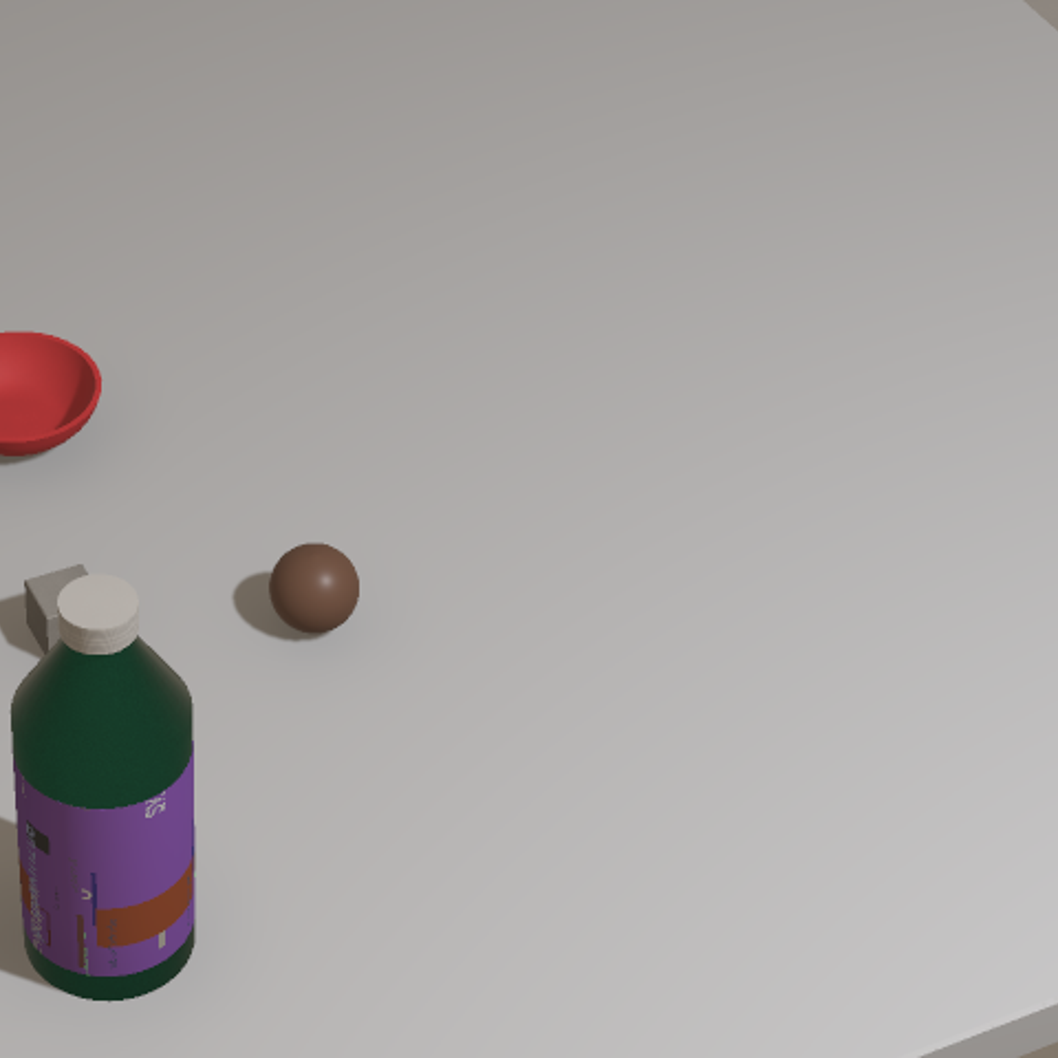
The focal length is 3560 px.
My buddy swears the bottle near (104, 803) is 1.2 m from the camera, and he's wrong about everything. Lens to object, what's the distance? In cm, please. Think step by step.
Real span ≈ 6.7 cm
Endpoints: (17, 788), (193, 785)
Span in pixels = √((193 - 17)² + (788 - 785)²) = 176 px
Distance from the camera = focal length × real span / span in pixels = 3560 × 6.7 / 176 = 135.5 cm
